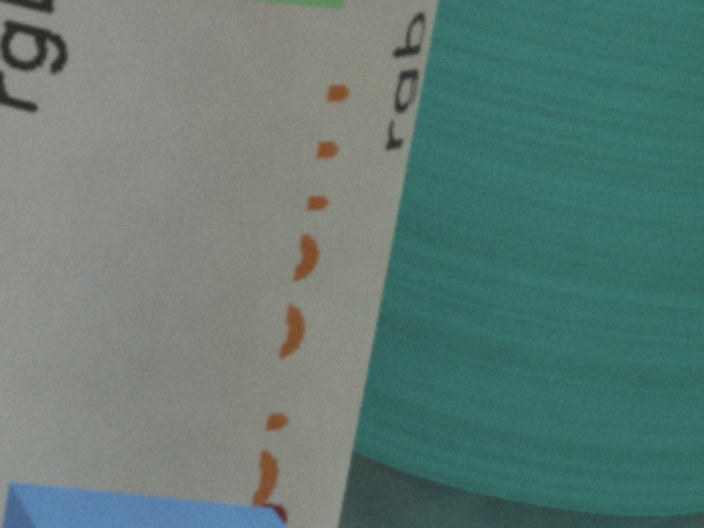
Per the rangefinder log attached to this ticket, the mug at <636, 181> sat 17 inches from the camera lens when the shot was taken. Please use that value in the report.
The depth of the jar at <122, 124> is 13 inches.
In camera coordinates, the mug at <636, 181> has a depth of 17 inches.
